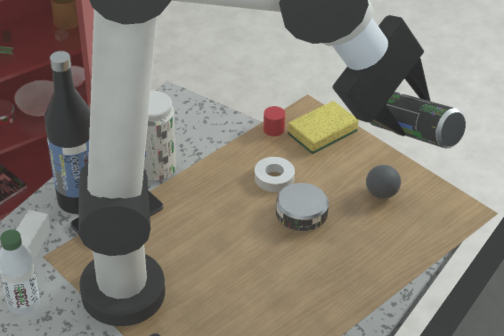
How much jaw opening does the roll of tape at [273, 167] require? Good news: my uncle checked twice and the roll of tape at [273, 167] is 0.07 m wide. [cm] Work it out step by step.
Physical size ~ 7.0 cm (as stated)
So the width is 7.0 cm.
